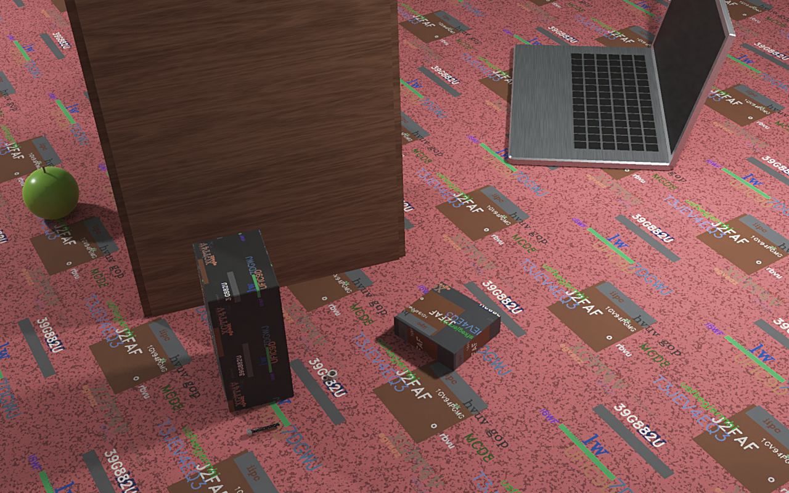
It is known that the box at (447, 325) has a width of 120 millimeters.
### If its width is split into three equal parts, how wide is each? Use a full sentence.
Going by the figure you gave, it's 40 millimeters.

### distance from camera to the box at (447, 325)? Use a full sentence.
Along the camera's viewing axis, the box at (447, 325) is 1464 millimeters out.

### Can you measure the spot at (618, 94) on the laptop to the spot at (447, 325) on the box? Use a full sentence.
The spot at (618, 94) on the laptop and the spot at (447, 325) on the box are 742 millimeters apart.

